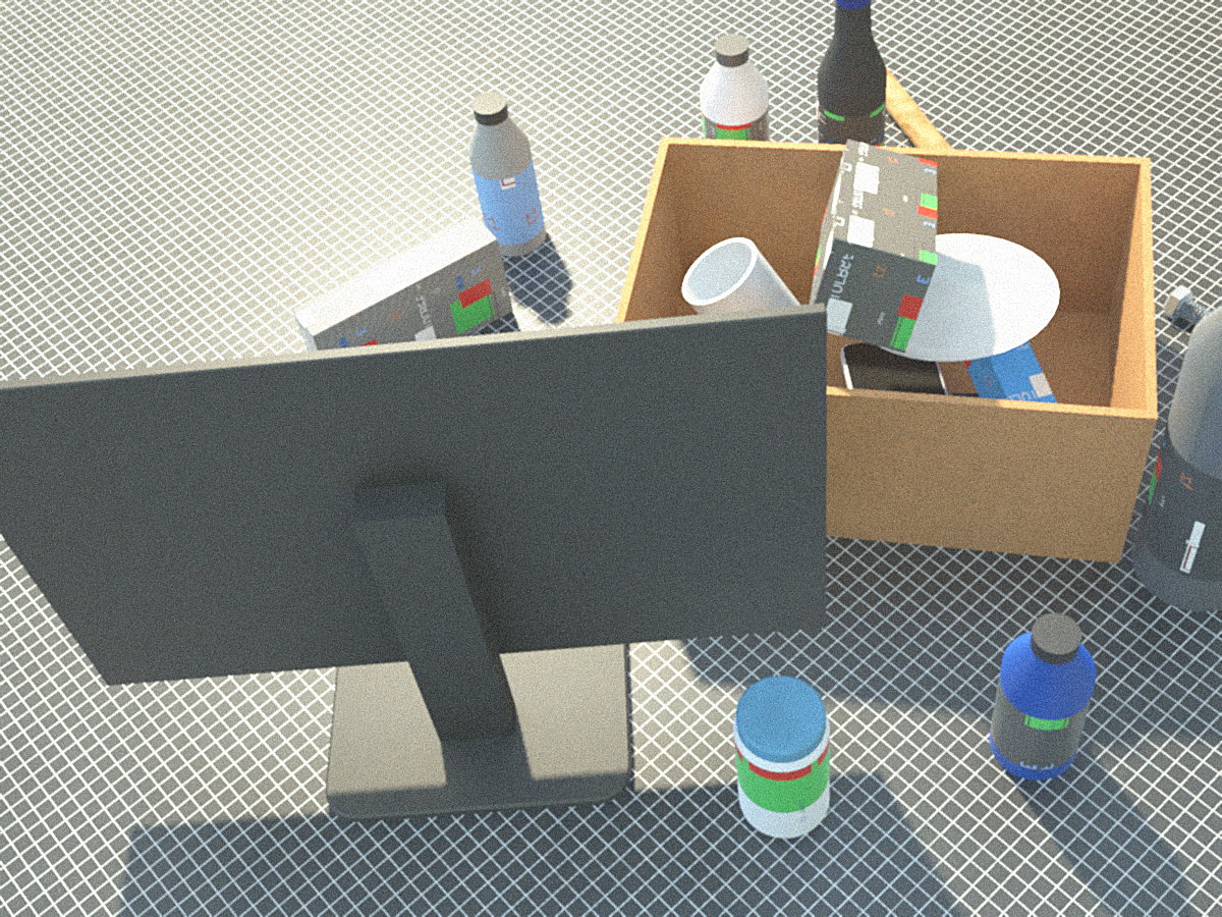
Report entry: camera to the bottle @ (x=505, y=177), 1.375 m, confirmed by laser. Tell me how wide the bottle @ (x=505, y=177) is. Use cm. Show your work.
Distance = 137.5 cm (as stated)
Edges: (474, 180), (533, 167)
Apparent size = sqrt((533 - 474)^2 + (180 - 167)^2) = 60 px
Focal length ≈ 1550 px
Physical size = distance * apparent size / focal length = 137.5 * 60 / 1550 = 5.3 cm
